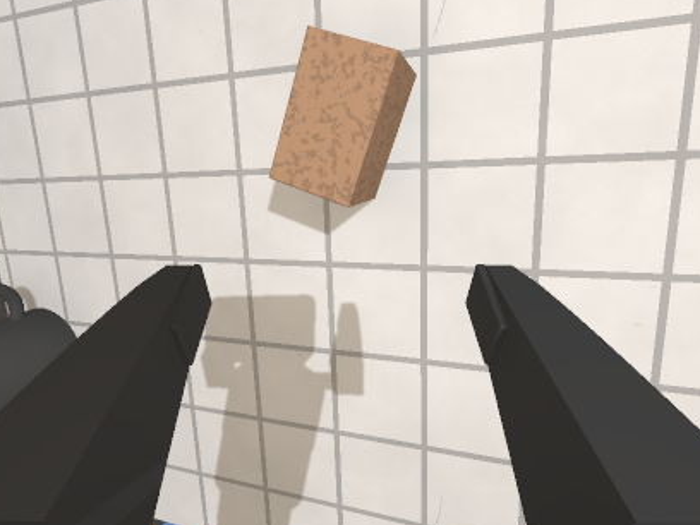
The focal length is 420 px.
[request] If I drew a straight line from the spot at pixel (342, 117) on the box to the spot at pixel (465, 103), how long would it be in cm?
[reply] About 7.7 centimeters.
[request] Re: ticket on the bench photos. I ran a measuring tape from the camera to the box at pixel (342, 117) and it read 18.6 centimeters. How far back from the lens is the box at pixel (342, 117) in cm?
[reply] No need to estimate: it's 18.6 centimeters.
